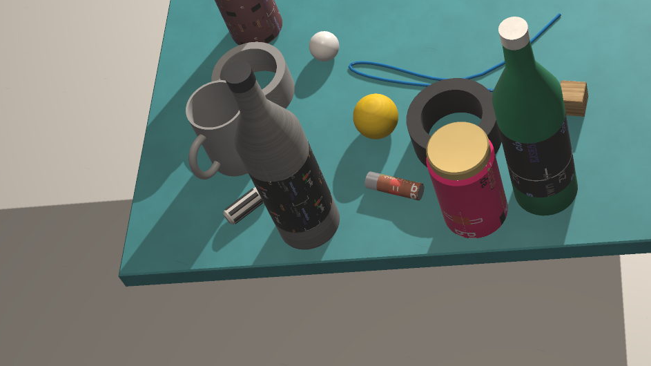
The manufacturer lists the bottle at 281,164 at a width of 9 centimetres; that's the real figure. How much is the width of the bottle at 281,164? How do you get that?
Real span ~ 9.0 cm (your figure)
There's nothing to calculate: the width is 9.0 cm.
